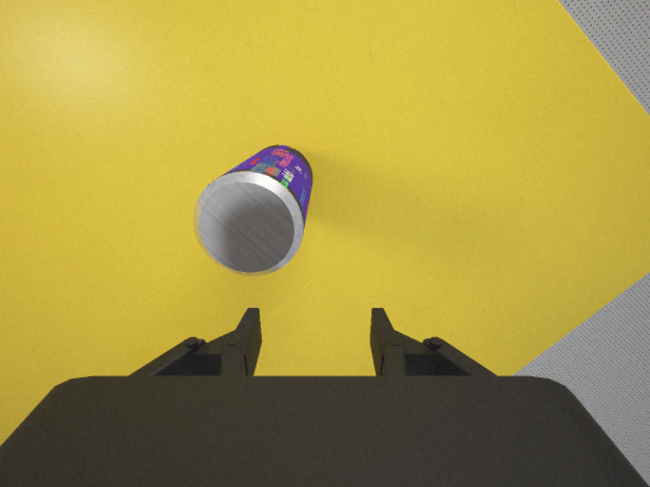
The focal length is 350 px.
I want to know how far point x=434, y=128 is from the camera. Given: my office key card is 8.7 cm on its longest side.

27.5 cm

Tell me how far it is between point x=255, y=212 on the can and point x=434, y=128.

18.1 cm

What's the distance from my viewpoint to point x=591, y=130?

27.5 cm

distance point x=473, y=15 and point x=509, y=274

21.4 cm

